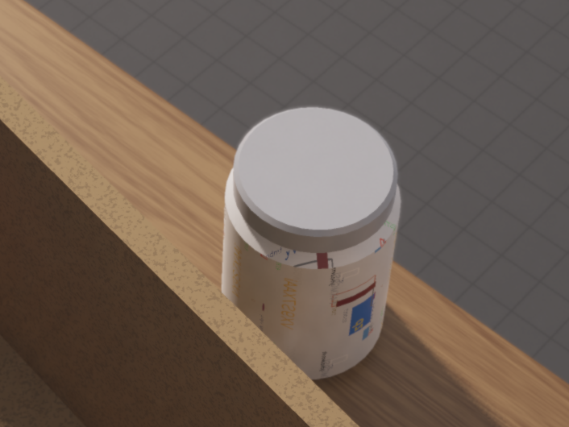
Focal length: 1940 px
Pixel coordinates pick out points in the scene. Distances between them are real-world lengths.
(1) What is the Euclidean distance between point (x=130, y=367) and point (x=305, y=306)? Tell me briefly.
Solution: About 89mm apart.
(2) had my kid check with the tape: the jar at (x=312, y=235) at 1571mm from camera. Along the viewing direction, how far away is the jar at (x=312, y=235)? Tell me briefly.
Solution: Using the given value, 1571mm.
